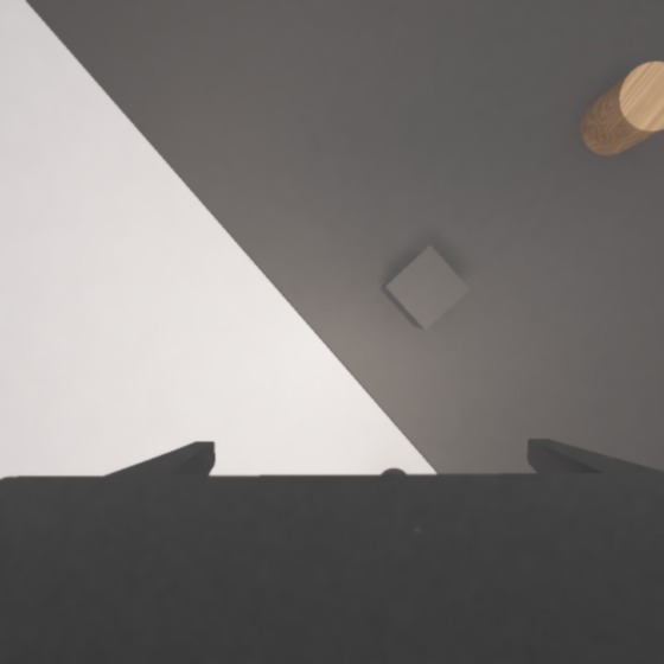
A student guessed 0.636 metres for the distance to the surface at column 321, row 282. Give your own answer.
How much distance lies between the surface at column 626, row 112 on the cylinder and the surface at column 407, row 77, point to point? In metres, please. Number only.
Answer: 0.178
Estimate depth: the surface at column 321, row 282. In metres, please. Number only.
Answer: 0.35
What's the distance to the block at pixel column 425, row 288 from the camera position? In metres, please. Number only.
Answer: 0.299
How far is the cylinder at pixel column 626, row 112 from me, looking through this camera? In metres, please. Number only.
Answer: 0.285
